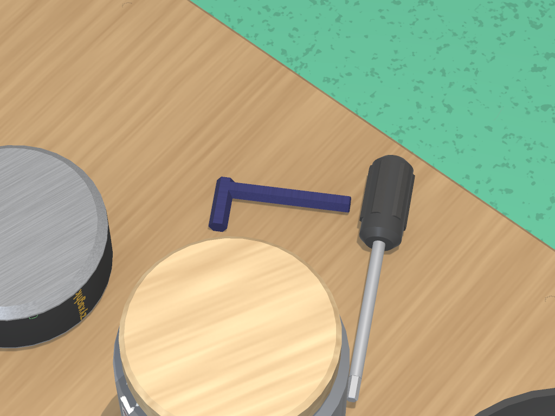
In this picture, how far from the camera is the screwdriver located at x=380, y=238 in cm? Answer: 78.3 centimeters
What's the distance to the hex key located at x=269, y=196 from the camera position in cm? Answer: 80.3 centimeters
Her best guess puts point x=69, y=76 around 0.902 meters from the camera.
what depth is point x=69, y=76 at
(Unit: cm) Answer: 84.3 centimeters
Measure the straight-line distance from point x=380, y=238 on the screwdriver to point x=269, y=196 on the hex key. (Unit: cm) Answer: 5.5 centimeters
